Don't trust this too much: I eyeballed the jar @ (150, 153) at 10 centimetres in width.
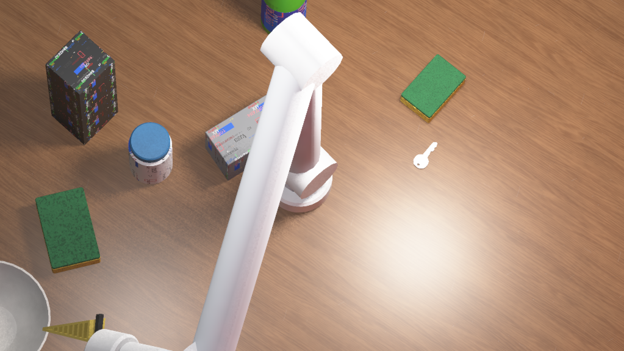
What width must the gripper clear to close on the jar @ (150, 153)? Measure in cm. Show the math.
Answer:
Distance from the camera ~ 496.8 cm
Opposite edges: (128, 154), (171, 152)
Apparent size = sqrt((171 - 128)**2 + (154 - 152)**2) = 43 px
Focal length ~ 3460 px
Real size = distance from the camera * apparent size / focal length = 496.8 * 43 / 3460 = 6.2 cm
